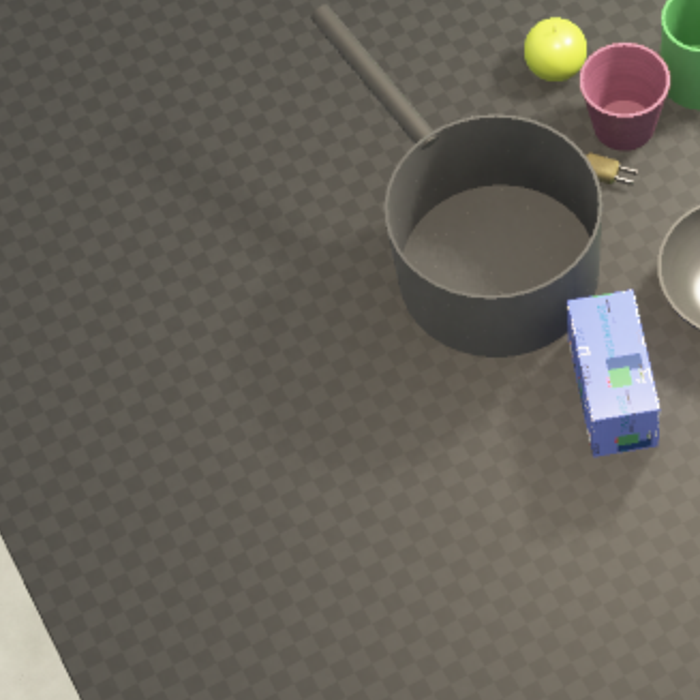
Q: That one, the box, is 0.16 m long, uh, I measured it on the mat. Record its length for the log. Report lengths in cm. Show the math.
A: Physical size = 16.0 cm (your figure)
No estimate is needed, so the answer is 16.0 cm.
